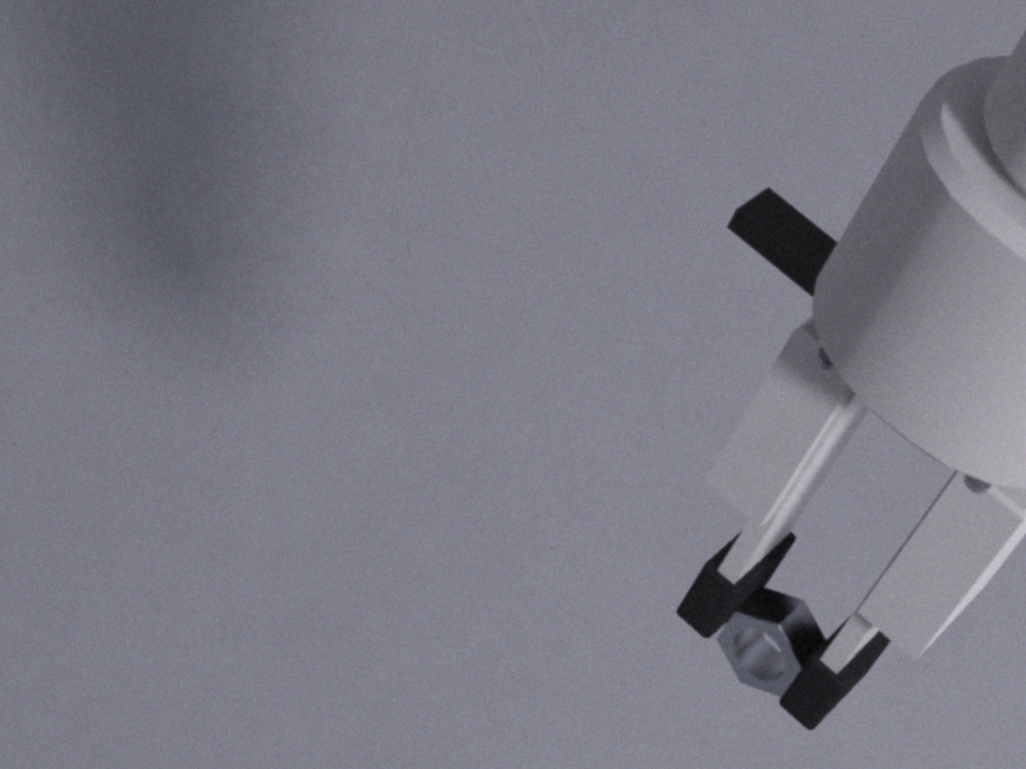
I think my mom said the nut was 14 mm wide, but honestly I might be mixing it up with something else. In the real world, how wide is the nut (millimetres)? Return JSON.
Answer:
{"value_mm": 18}
